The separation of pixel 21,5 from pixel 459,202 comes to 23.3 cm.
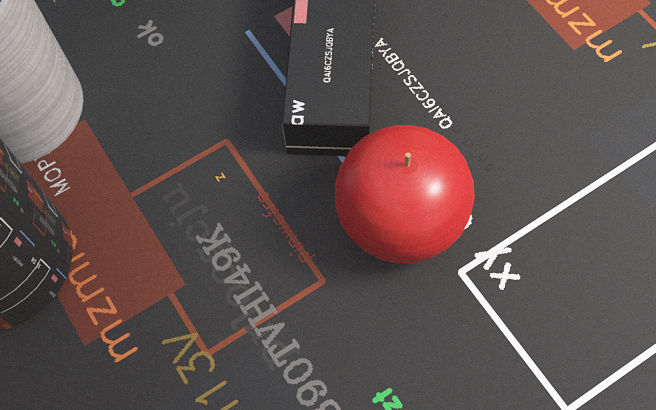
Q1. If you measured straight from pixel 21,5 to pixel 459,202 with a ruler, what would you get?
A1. 23.3 cm.

